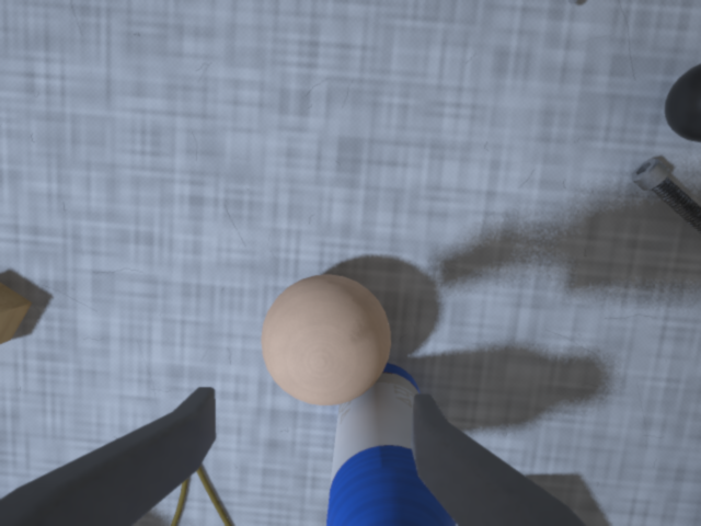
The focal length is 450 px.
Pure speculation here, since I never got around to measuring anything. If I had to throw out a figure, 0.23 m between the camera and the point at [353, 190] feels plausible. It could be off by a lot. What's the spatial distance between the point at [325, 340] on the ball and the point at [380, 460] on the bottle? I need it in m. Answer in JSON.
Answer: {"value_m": 0.055}
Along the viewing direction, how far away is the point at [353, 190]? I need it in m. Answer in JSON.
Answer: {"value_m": 0.254}
